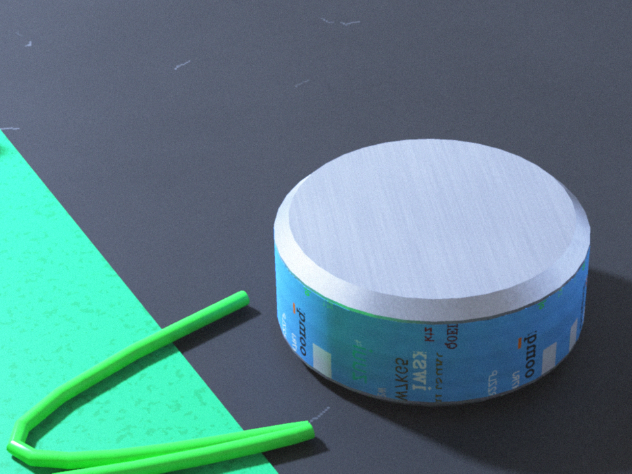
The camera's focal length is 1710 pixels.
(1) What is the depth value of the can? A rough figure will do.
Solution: 17 inches.
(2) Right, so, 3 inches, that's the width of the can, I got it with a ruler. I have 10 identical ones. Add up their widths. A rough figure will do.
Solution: 30 inches.
